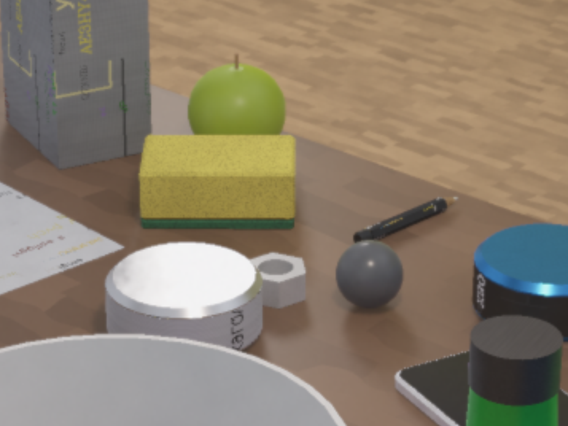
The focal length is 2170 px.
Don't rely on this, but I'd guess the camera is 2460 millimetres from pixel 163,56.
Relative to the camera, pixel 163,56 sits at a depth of 3319 millimetres.
